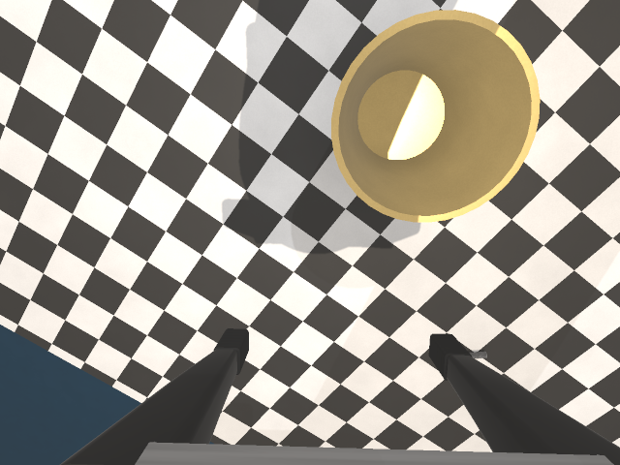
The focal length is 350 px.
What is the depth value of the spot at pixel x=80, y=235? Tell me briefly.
The camera is 0.253 m from the spot at pixel x=80, y=235.
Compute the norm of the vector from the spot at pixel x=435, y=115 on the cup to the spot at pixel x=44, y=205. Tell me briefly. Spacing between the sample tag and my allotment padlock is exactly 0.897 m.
Straight line: 0.267 m.
